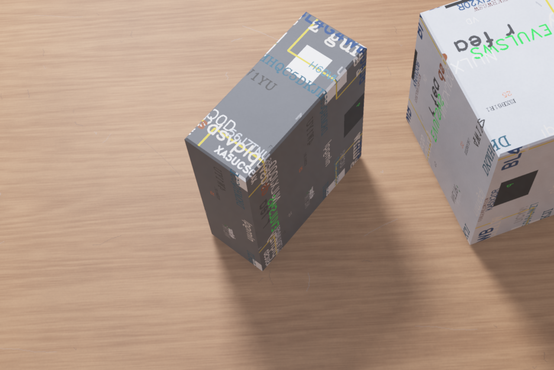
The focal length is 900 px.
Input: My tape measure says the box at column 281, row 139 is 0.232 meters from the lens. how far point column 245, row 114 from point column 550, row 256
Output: 0.109 meters
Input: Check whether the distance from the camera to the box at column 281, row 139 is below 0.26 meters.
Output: Yes
